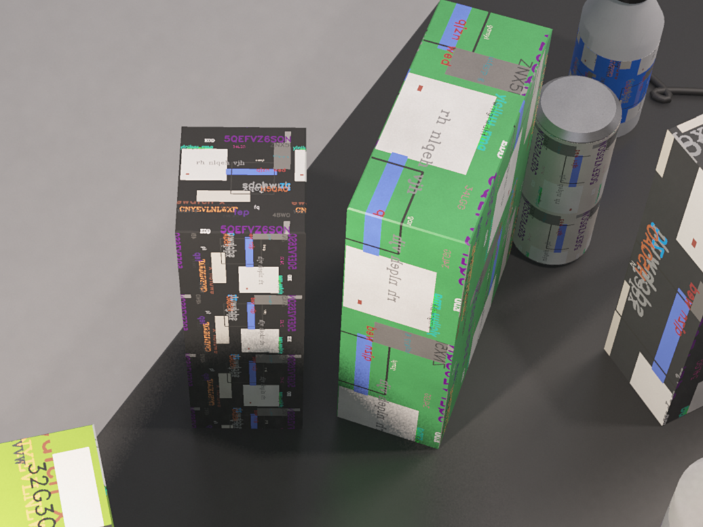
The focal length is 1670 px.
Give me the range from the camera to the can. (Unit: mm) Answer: 1011 mm
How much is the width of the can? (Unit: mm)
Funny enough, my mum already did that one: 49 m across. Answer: It looks closer to 49 mm, so I'd double-check that 49 m.
